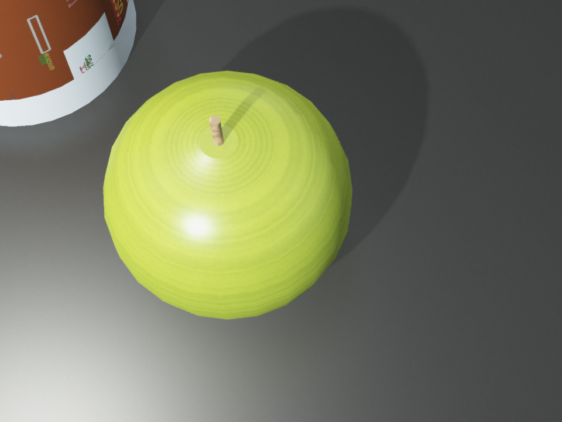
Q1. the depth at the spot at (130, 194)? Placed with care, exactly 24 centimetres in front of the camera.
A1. 24 centimetres

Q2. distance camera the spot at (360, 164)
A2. 29 centimetres

